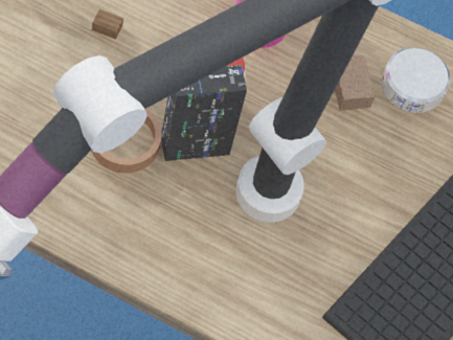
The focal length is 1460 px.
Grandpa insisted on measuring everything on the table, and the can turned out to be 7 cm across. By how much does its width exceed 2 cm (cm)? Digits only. 5
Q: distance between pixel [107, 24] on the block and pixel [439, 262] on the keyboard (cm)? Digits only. 44
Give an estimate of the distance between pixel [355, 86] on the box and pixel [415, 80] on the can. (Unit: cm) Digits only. 7
